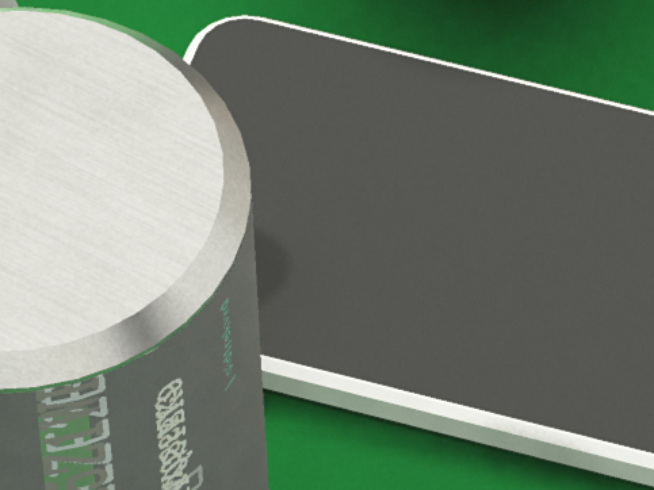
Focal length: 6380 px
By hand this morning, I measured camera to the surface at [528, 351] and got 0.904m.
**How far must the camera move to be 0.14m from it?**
0.764m

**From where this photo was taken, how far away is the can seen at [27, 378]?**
roughly 0.8m

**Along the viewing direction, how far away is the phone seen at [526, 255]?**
roughly 0.914m

